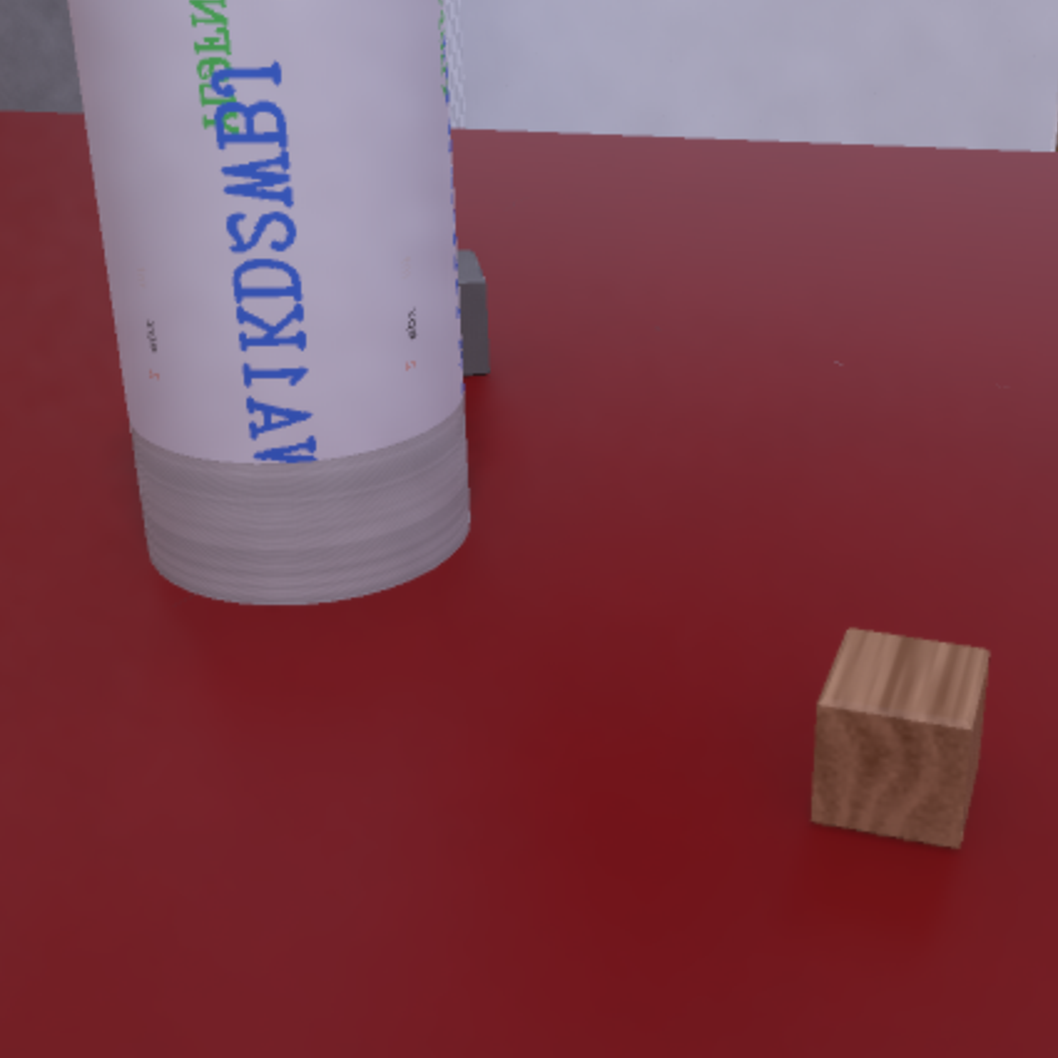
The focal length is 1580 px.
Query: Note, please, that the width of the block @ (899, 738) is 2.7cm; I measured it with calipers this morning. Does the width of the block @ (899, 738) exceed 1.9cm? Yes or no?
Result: yes
